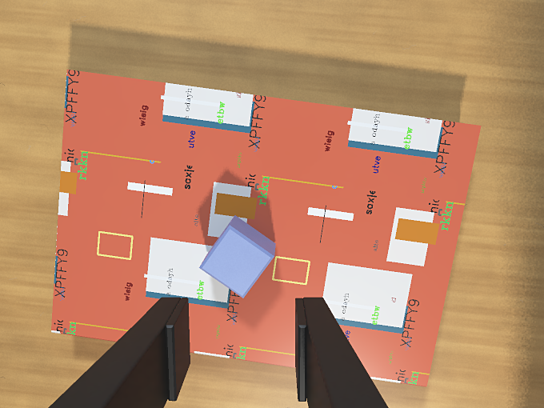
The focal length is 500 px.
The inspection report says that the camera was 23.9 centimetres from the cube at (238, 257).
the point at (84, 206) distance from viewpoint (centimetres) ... 26.4
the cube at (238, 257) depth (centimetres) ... 23.9
